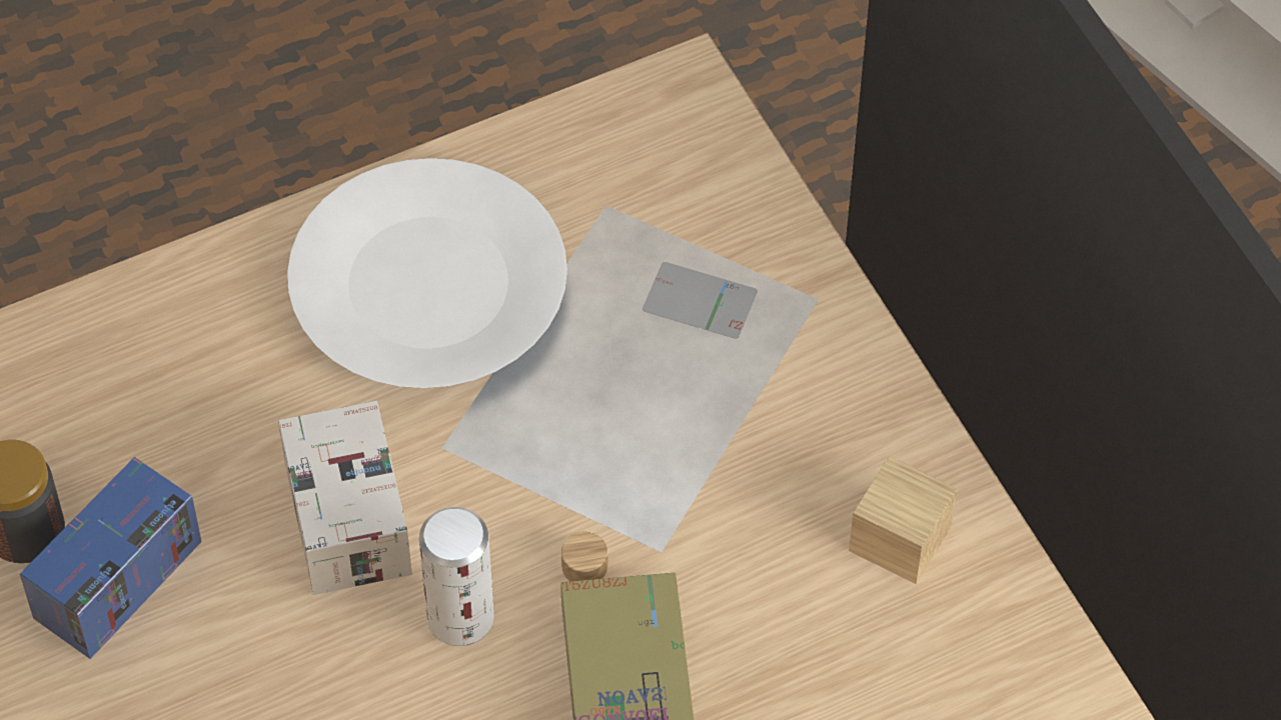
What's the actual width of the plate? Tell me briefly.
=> Just about 0.23 m.
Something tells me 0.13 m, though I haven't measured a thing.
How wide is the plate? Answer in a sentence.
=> I'd say 0.23 m.
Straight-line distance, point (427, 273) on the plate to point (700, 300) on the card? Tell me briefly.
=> Approximately 0.23 m.
